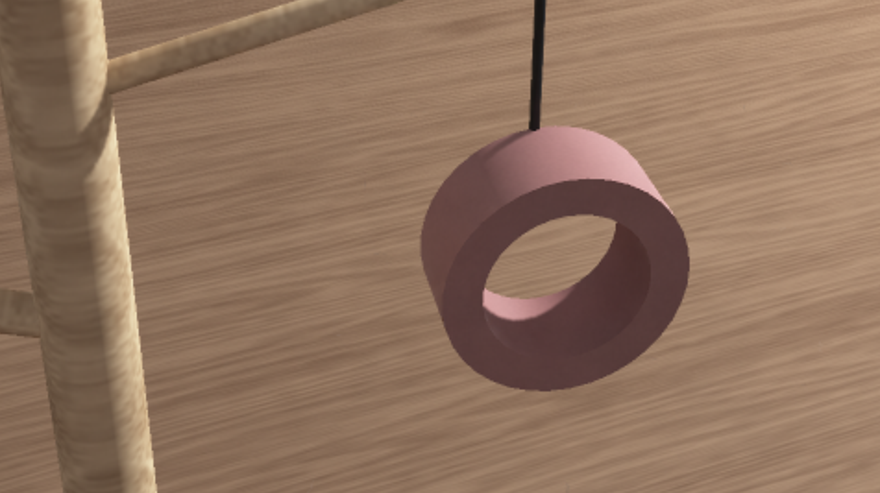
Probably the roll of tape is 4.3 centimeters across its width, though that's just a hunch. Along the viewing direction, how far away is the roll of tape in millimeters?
263 mm
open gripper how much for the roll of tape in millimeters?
45 mm
